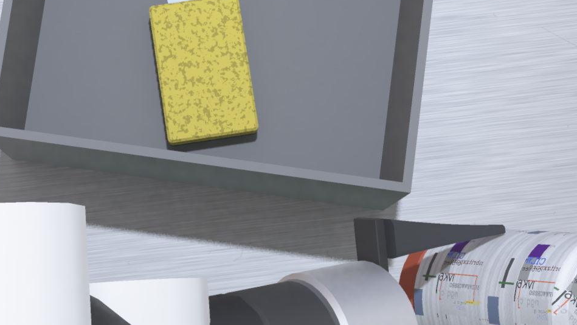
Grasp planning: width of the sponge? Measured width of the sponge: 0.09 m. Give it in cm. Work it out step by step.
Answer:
Real size ≈ 9.0 cm (your figure)
There's nothing to calculate: the width is 9.0 cm.
